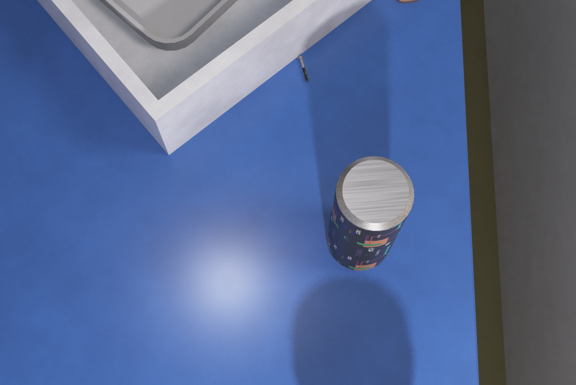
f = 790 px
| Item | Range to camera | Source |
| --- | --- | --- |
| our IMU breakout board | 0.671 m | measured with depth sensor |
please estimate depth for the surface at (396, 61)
Approximately 0.709 m.
